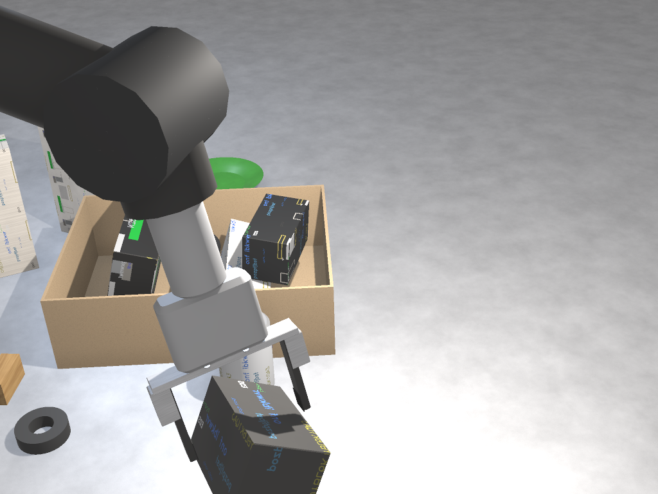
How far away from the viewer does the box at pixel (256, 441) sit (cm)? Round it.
The box at pixel (256, 441) sits 66 centimetres from the camera.
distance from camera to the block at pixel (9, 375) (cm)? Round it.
Seen from the camera, the block at pixel (9, 375) lies at a depth of 115 centimetres.
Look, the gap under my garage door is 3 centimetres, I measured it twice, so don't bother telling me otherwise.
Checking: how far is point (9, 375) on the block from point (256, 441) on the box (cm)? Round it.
The Euclidean distance from point (9, 375) on the block to point (256, 441) on the box measures 62 centimetres.
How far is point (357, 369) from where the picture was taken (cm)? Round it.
Seen from the camera, point (357, 369) lies at a depth of 118 centimetres.
